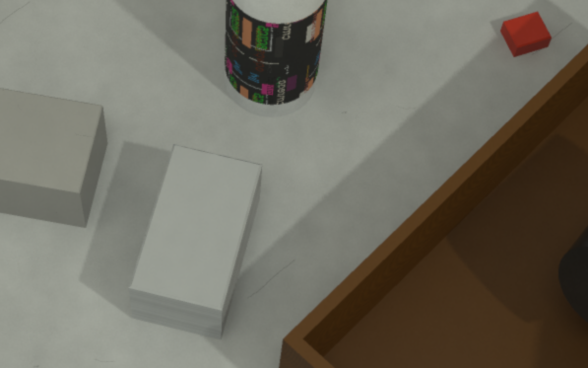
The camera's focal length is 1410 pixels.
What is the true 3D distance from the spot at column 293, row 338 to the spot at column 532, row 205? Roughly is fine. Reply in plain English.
I get 20 centimetres.

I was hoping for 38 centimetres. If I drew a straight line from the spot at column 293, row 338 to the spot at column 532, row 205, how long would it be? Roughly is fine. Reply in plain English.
Looks like 20 centimetres.

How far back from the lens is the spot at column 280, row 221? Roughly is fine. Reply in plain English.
84 centimetres, roughly.

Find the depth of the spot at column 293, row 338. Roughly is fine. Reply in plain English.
Close to 72 centimetres.

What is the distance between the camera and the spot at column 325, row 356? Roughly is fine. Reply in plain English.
Maybe 80 centimetres.

